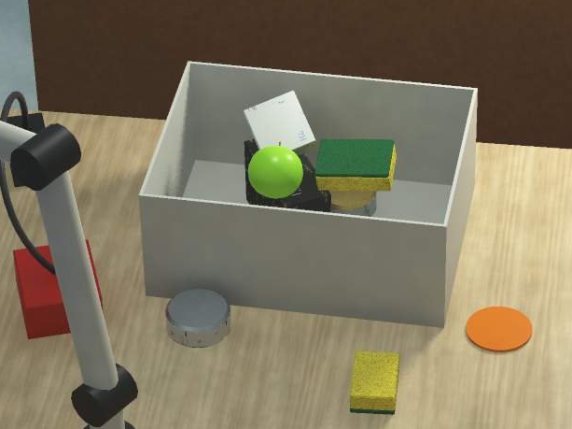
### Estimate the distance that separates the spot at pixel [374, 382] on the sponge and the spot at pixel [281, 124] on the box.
0.41 m

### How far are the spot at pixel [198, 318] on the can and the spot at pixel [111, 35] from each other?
0.77 m

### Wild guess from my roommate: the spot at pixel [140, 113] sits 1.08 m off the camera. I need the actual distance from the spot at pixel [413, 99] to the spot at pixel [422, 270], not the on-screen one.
0.3 m

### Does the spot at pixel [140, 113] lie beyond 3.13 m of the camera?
yes

